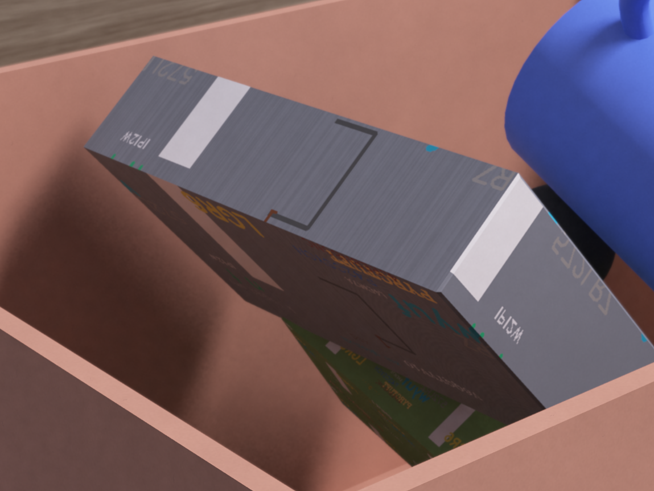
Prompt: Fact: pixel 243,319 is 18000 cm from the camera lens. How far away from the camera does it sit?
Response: That 18000 cm doesn't fit this picture. I'd estimate 68 cm.

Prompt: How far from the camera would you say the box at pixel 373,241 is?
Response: Approx. 47.3 cm.

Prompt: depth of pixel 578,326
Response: Approx. 49 cm.

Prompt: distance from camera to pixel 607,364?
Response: Approx. 50.3 cm.

